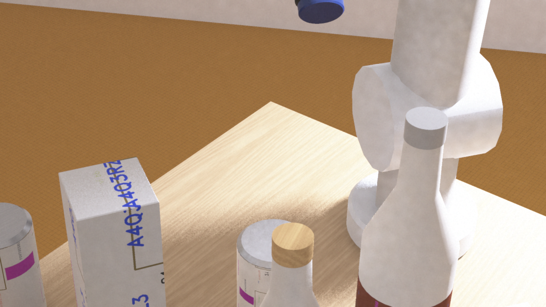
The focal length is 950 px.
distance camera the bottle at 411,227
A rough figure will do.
70 cm
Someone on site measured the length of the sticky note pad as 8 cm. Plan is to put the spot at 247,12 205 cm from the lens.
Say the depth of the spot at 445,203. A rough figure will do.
98 cm
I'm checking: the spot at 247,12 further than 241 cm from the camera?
yep
